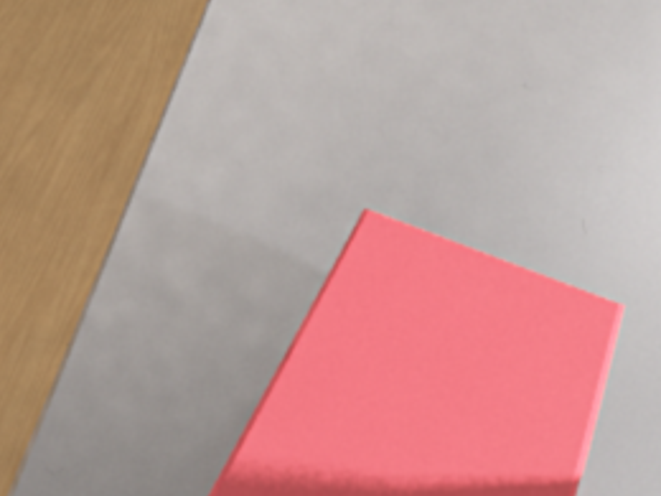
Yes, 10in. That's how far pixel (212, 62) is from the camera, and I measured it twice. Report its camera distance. 10in
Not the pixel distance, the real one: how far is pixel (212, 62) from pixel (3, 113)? 56.2in
